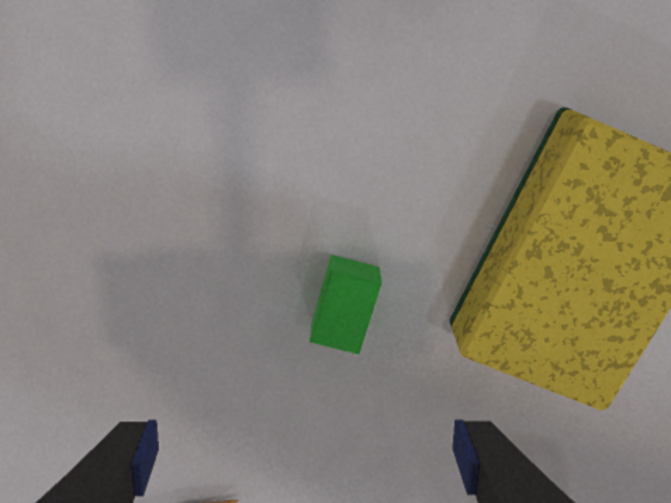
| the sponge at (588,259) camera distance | 28.1 centimetres. |
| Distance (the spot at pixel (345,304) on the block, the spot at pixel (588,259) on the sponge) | 9.8 centimetres. |
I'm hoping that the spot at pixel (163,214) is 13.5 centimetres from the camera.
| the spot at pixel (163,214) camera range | 31.1 centimetres. |
